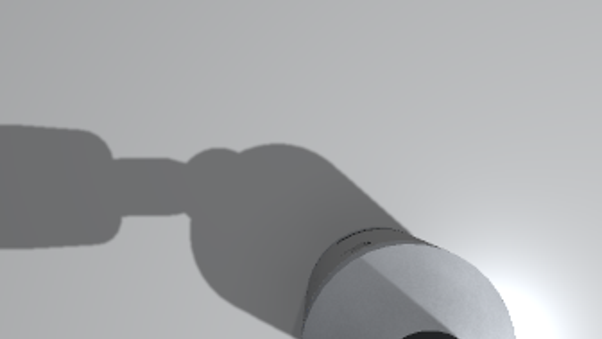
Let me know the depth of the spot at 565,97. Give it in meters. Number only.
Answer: 0.312
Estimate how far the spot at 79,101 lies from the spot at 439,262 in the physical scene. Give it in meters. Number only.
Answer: 0.204
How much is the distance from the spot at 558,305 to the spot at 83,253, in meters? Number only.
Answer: 0.233
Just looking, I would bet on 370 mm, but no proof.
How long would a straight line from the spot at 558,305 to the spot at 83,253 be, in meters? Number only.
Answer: 0.233
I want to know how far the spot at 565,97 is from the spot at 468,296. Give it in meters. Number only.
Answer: 0.169
